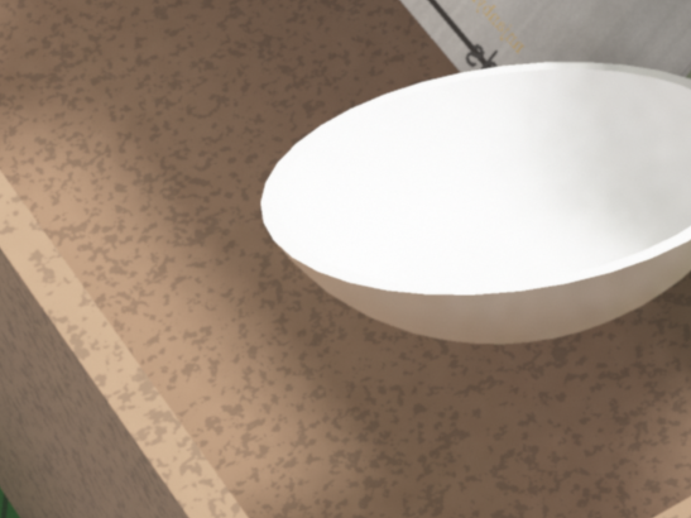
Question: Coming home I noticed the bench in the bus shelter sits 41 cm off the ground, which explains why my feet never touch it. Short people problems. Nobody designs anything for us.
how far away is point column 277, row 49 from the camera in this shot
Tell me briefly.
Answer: Around 86.6 cm.

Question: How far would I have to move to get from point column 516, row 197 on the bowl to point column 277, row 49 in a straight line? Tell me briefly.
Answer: About 15.4 cm.

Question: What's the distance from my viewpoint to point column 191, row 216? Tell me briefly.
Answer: Approximately 83.7 cm.

